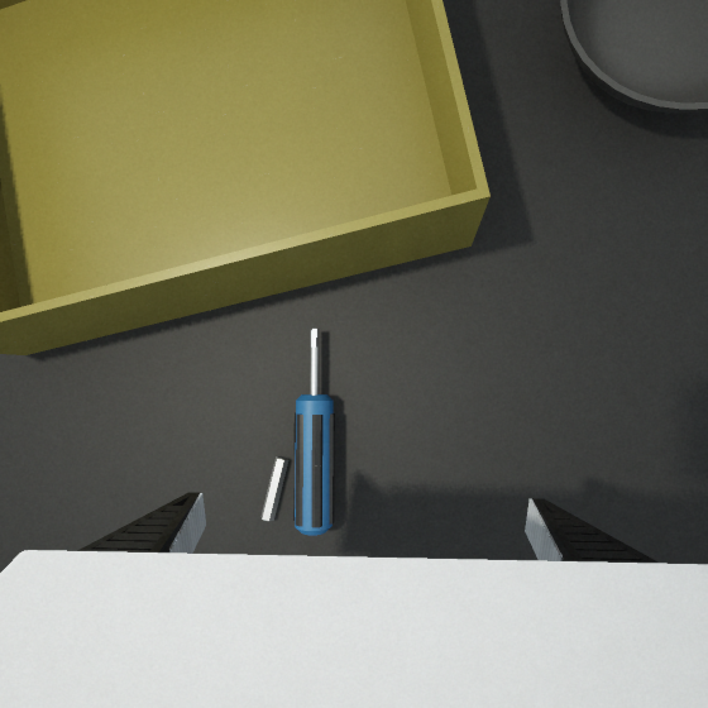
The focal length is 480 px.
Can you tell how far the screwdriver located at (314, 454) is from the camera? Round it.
24 cm
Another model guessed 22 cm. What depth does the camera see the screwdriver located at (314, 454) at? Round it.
24 cm
